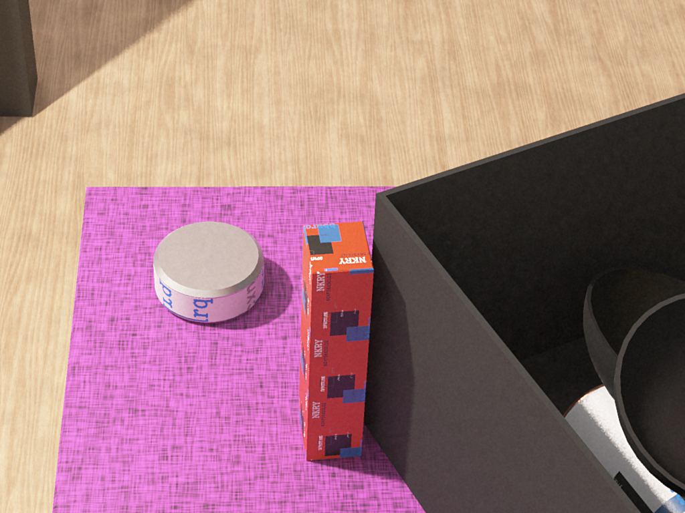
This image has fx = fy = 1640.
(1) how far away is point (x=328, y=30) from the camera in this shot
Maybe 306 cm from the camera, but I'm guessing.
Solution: 277.1 cm.
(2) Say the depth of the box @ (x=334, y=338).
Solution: 108.1 cm.
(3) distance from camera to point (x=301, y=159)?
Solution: 252.5 cm.
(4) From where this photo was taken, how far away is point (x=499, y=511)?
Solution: 102.2 cm.
